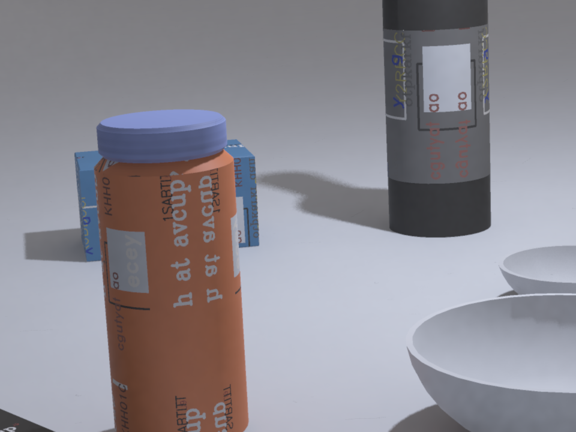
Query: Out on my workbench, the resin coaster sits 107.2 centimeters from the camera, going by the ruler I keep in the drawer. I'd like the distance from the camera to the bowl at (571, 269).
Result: ~84.2 centimeters.
